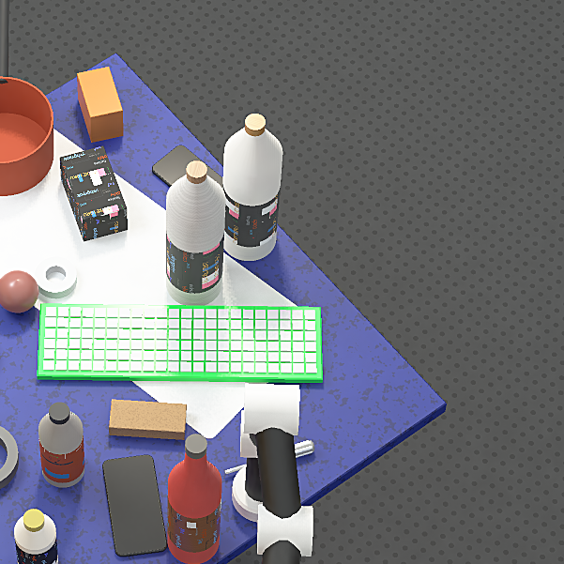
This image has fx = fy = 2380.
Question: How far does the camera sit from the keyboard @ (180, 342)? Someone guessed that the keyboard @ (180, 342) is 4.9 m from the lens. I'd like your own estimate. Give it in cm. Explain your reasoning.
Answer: Physical span ≈ 43.2 cm
Opposite edges: (39, 341), (321, 344)
Apparent span = √((321 - 39)² + (344 - 341)²) = 282 px
Depth = focal length · physical span / apparent span = 2380 · 43.2 / 282 = 364.6 cm
